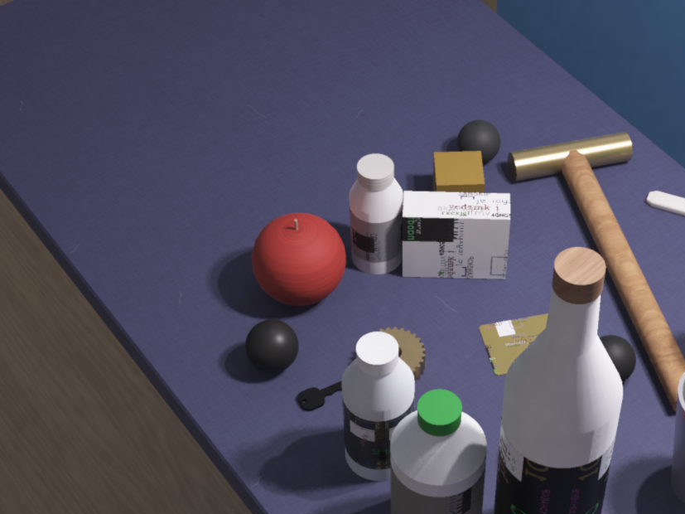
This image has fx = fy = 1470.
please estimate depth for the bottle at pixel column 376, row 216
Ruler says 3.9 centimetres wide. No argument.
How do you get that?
Real size ~ 3.9 cm (given)
Edge pixels: (349, 213), (402, 213)
Size in the image = 402 - 349 = 53 px
Distance = focal length * real size / size in the image = 1470 * 3.9 / 53 = 108.2 cm
